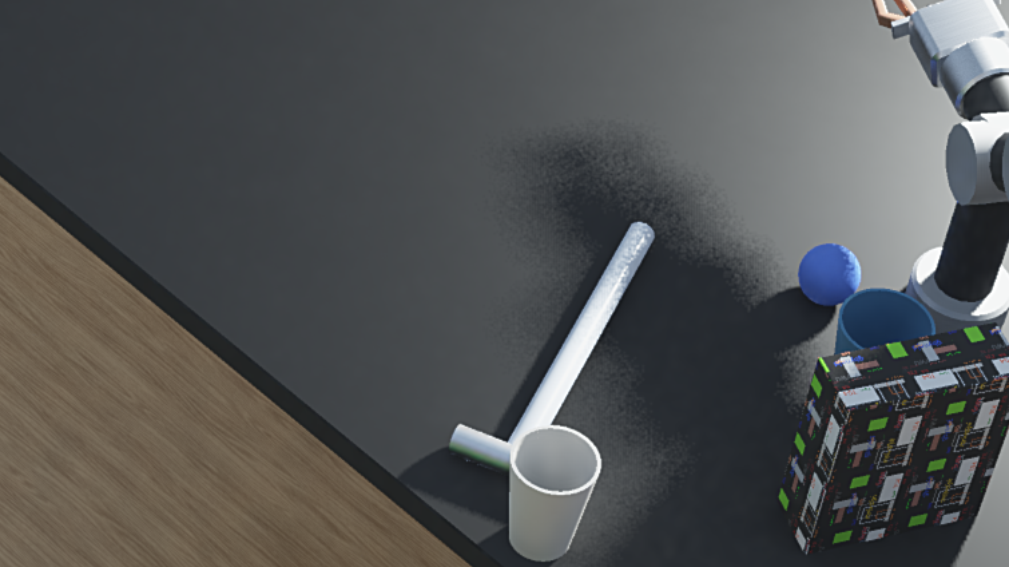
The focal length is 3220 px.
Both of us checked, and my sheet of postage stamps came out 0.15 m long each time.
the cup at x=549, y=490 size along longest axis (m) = 0.11
